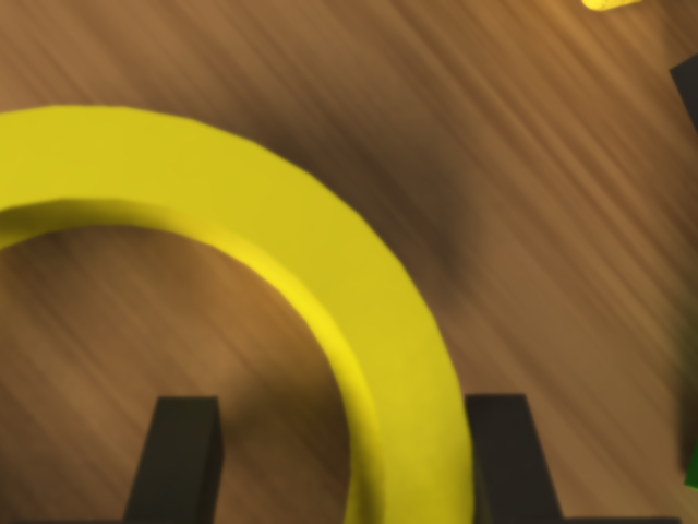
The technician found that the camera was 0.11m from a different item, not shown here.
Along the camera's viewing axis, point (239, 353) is 0.126m out.
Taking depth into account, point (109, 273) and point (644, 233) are 0.093m apart.
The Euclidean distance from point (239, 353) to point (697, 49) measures 0.101m.
